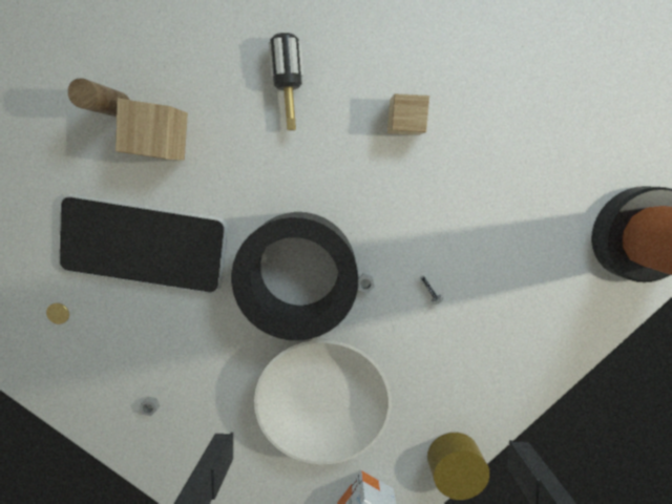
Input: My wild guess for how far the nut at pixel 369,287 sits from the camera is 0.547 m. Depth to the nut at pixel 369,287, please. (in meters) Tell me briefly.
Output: 0.399 m.
